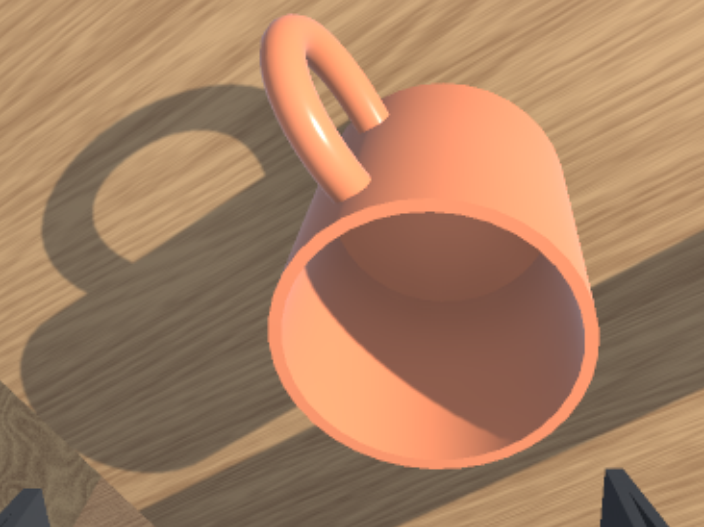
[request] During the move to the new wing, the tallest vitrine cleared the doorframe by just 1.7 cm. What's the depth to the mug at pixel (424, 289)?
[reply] 25 cm.
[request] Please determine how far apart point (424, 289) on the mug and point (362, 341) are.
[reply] approx 4 cm
